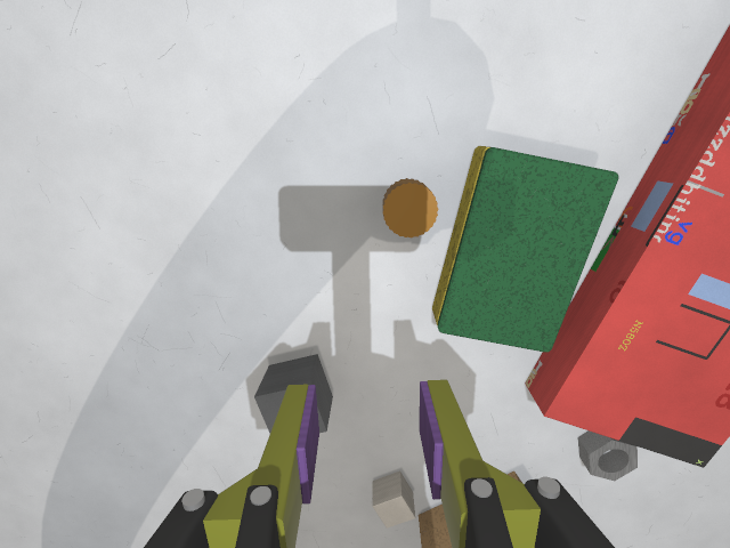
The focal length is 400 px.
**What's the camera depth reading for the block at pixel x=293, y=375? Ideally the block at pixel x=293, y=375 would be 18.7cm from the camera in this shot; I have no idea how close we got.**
Estimated at 26.1cm.

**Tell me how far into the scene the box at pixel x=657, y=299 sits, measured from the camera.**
I'd estimate 22cm.

